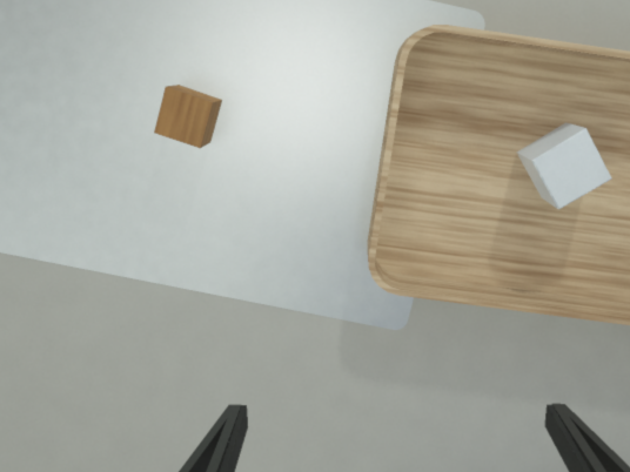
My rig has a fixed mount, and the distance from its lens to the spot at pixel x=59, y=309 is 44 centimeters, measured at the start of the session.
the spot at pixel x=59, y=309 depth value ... 44 centimeters
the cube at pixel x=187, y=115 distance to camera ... 36.6 centimeters
